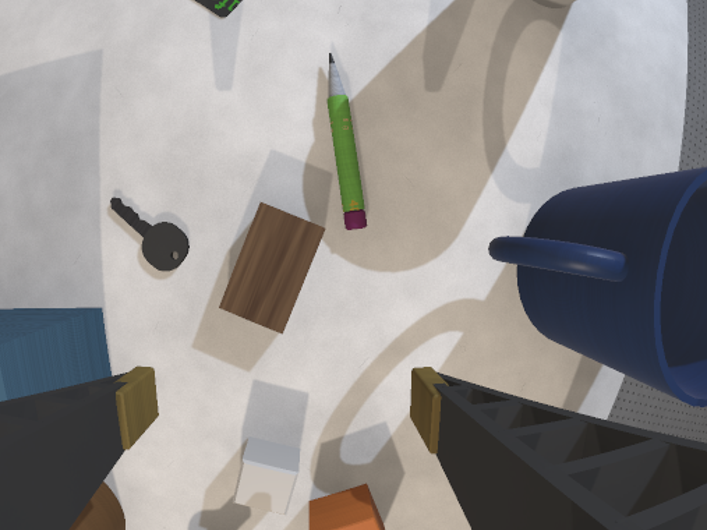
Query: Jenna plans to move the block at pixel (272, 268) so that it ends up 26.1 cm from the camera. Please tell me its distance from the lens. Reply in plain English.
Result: 18.7 cm from the camera.
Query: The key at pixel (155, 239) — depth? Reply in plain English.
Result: It's 19.6 cm away.
